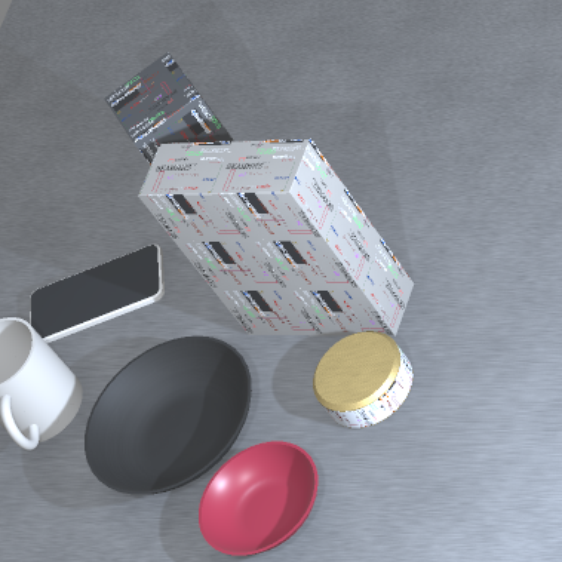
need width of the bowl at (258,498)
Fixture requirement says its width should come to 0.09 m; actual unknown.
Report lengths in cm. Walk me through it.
Depth ≈ 254.2 cm
Opposite edges: (202, 498), (315, 498)
Apparent size = 315 - 202 = 113 px
Focal length ≈ 2920 px
Real size = depth * apparent size / focal length = 254.2 * 113 / 2920 = 9.8 cm
